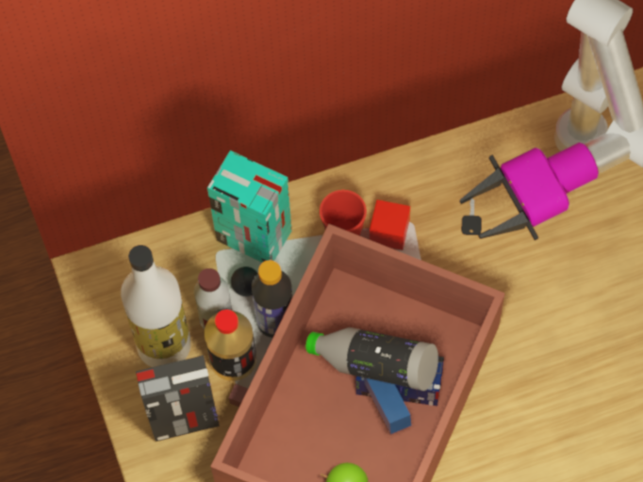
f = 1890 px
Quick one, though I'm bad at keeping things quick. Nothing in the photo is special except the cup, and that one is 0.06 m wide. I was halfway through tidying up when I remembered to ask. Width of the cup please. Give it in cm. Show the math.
Actual span ≈ 6.0 cm (your figure)
Answer: 6.0 cm
